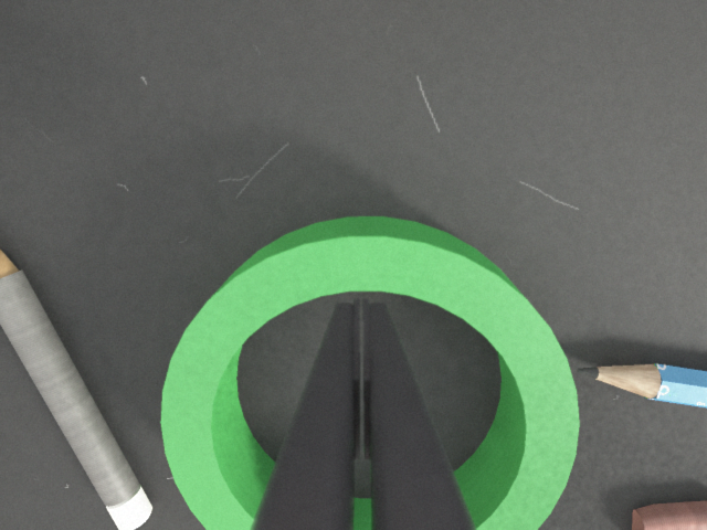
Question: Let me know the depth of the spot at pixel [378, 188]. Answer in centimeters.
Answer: It's about 12.9 cm away.

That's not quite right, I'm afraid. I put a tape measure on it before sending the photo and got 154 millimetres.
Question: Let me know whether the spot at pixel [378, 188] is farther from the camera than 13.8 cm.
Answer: yes

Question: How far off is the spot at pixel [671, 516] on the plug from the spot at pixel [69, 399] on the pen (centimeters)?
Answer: It comes to 20.8 cm.

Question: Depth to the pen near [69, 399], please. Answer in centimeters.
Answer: The depth is 16.5 cm.

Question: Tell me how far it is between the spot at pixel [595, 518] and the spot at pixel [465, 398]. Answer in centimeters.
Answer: I get 7 cm.

